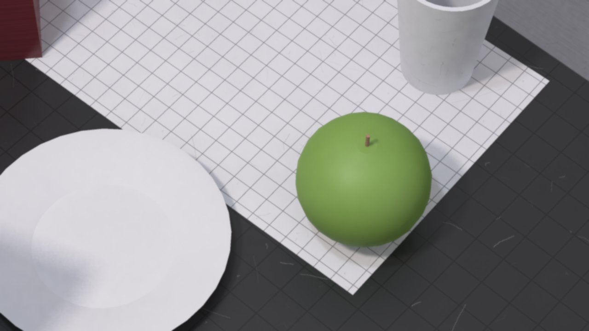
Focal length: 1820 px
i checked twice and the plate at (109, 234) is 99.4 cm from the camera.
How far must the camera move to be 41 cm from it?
58.4 cm
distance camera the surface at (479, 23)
approximately 99.3 cm
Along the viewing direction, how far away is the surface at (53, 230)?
approximately 99.5 cm
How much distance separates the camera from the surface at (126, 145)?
approximately 101.6 cm
